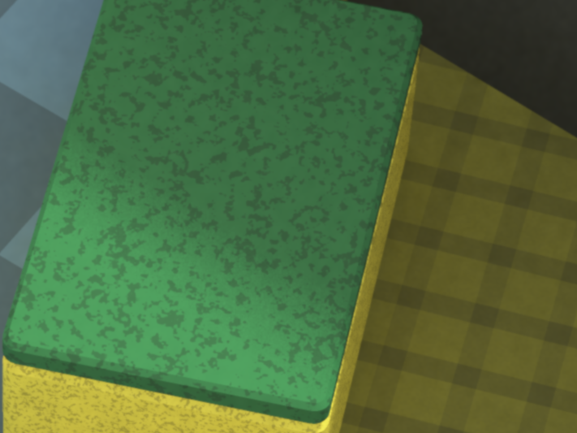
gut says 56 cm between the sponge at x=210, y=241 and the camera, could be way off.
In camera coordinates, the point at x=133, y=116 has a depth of 79.5 cm.
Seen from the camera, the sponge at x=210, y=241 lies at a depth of 78 cm.
